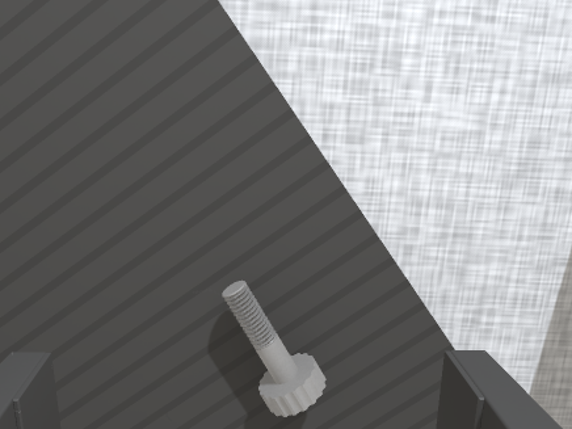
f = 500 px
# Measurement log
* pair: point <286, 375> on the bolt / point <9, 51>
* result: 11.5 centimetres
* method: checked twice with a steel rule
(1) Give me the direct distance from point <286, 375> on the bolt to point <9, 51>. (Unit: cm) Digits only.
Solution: 11.5
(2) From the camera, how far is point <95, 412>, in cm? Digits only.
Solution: 15.2
